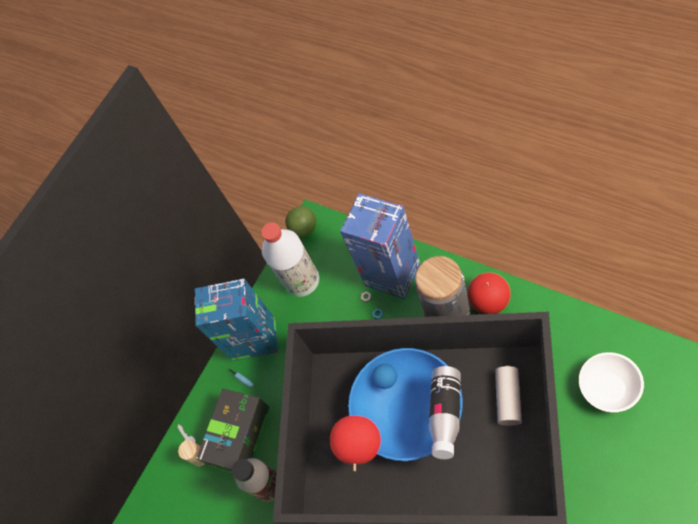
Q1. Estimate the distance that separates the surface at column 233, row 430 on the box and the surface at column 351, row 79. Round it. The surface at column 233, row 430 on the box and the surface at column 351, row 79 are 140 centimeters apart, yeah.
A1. 140 centimeters

